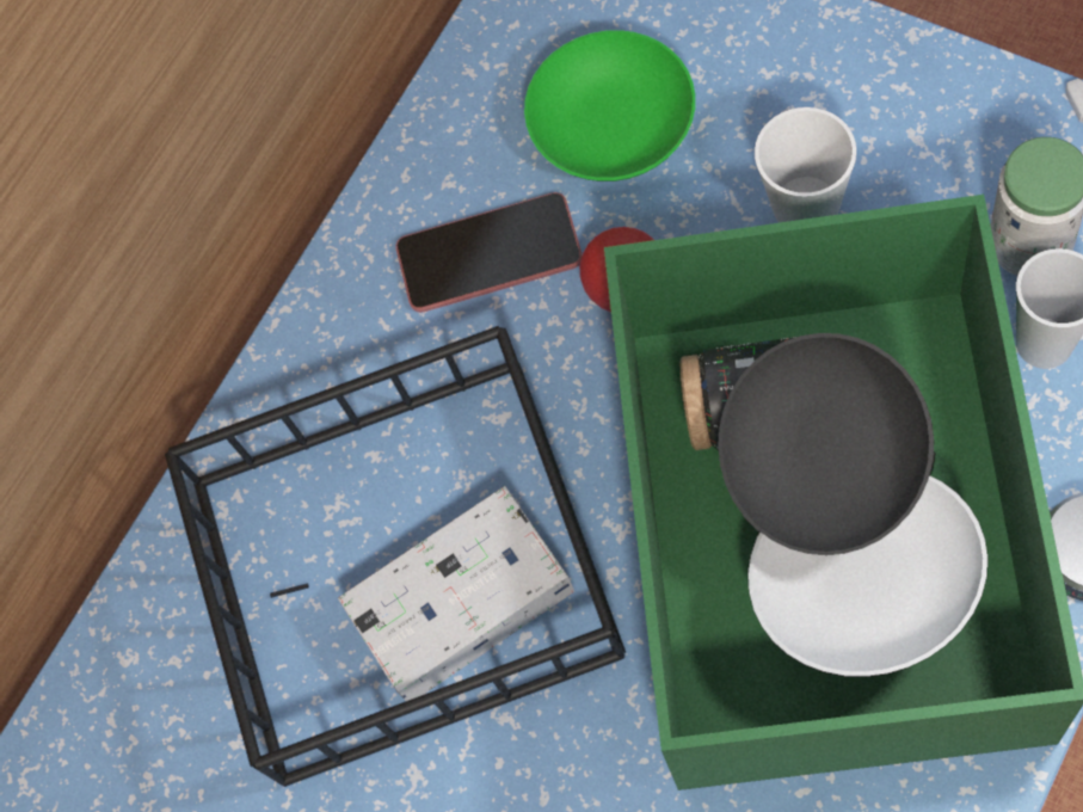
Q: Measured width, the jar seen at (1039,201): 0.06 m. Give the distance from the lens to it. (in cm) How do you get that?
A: Physical span ≈ 6.0 cm (as stated)
Edges: (996, 198), (1082, 215)
Apparent span = √((1082 − 996)² + (215 − 198)²) = 88 px
Focal length ≈ 1820 px
Distance = focal length × physical span ÷ apparent span = 1820 × 6.0 ÷ 88 = 124.1 cm
